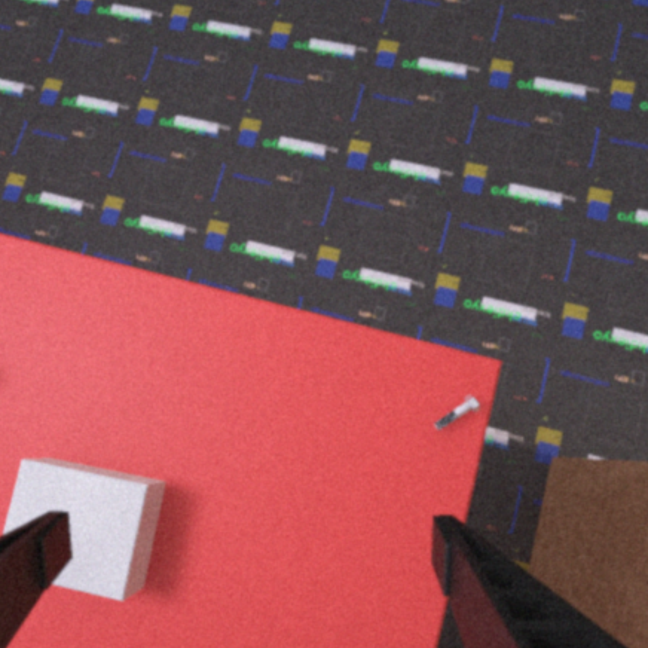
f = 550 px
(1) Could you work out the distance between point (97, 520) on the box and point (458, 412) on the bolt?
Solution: Around 0.219 meters.
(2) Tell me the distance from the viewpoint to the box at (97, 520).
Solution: Around 0.306 meters.
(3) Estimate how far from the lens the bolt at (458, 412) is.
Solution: Around 0.334 meters.
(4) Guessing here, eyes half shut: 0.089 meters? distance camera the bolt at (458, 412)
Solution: Around 0.334 meters.
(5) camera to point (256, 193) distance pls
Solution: Around 1.228 meters.
